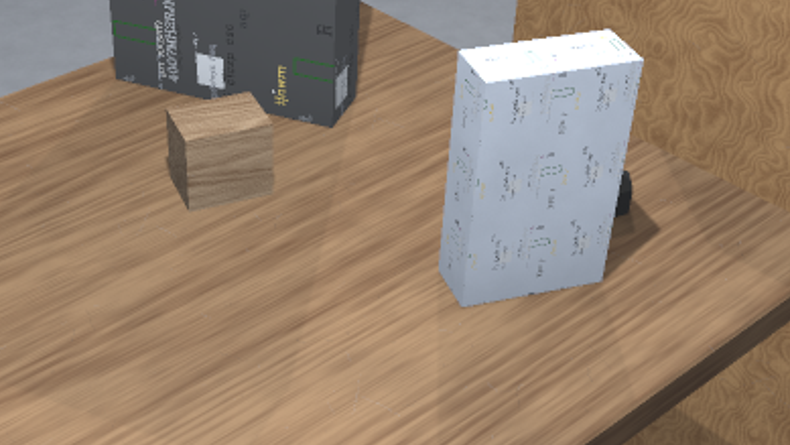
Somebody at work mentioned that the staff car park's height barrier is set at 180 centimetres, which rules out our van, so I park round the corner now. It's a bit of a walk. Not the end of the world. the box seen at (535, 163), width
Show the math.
Distance from the camera ≈ 72.2 cm
Opposite edges: (450, 159), (620, 175)
Apparent span = √((620 - 450)² + (175 - 159)²) = 171 px
Focal length ≈ 1210 px
Real span = distance from the camera × apparent span / focal length = 72.2 × 171 / 1210 = 10.2 cm
